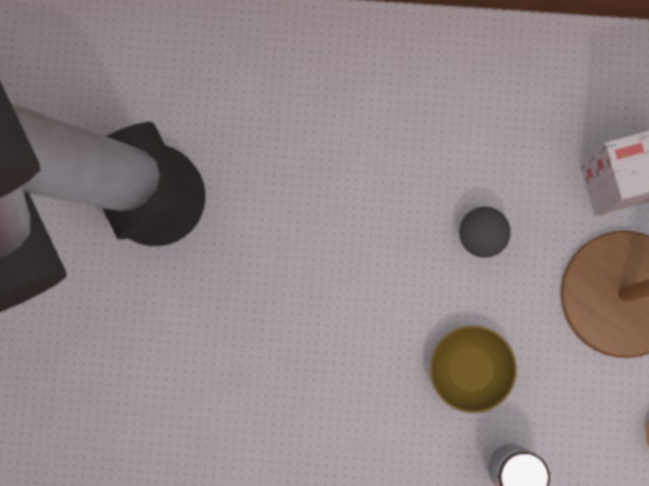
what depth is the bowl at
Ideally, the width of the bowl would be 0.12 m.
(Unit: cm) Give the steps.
Physical size ~ 9.4 cm
Edges: (430, 369), (516, 369)
Size in the image = 516 - 430 = 86 px
Focal length ~ 1370 px
Distance = focal length * physical size / size in the image = 1370 * 9.4 / 86 = 149.7 cm
